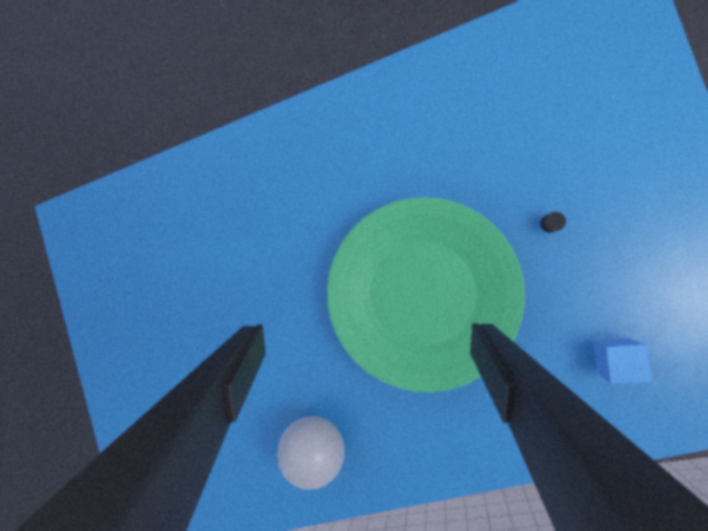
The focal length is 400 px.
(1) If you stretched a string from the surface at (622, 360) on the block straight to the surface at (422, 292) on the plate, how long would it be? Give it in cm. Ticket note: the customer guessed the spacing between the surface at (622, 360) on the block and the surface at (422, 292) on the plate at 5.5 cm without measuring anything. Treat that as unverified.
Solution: ~15.6 cm
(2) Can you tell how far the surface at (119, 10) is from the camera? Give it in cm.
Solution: ~41.8 cm
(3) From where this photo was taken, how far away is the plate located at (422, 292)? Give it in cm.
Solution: ~35.1 cm
